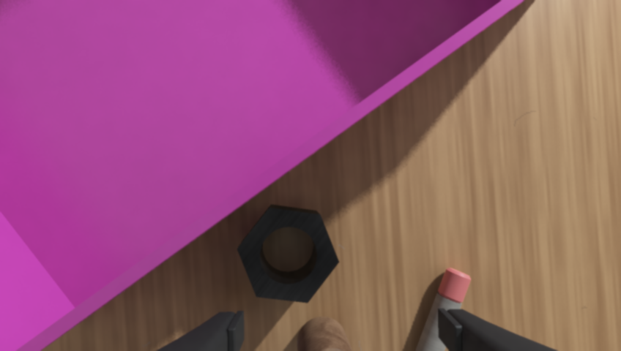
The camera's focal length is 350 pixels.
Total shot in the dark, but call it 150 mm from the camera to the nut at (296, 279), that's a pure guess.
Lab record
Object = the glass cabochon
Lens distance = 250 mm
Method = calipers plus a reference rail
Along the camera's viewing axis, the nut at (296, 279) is 130 mm out.
